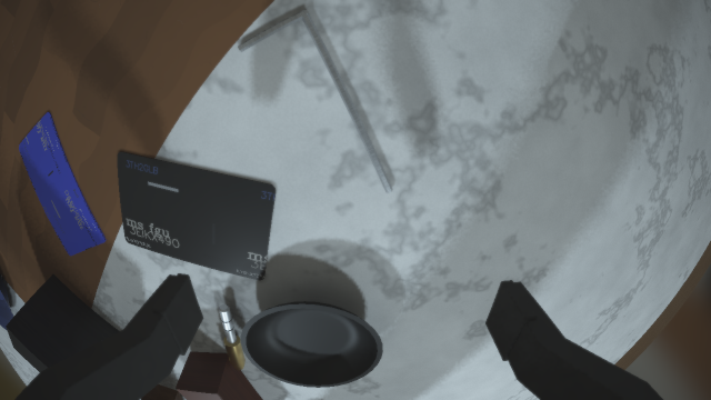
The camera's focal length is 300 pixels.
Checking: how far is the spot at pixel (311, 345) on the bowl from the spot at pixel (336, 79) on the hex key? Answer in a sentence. That's roughly 0.145 meters.
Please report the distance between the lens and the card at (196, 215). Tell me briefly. About 0.126 meters from the camera.
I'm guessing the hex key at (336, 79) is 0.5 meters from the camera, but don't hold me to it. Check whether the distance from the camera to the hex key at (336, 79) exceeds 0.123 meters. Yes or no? No.
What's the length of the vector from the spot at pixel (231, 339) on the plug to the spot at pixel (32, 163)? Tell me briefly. roughly 0.176 meters
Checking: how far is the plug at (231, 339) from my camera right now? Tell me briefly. About 0.153 meters.
